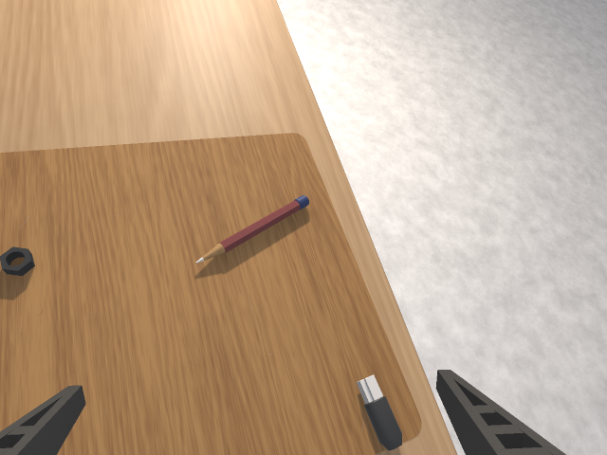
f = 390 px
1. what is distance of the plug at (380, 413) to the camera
Approximately 25.8 centimetres.
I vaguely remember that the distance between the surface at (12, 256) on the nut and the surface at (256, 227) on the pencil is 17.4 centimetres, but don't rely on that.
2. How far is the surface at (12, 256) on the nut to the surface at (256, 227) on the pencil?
Roughly 16.4 centimetres in a straight line.
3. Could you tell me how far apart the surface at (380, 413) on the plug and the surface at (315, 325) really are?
Straight line: 7.3 centimetres.
